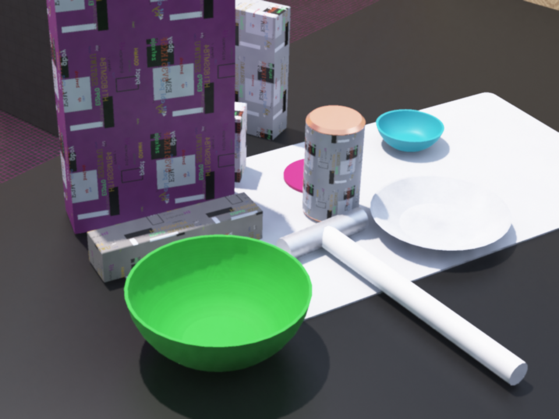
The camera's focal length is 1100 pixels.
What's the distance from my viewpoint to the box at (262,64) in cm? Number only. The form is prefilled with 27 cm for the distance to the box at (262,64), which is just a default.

137.6

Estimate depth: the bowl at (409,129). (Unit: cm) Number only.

144.2

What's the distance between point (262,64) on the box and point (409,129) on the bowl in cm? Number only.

21.6

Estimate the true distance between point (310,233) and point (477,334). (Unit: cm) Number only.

23

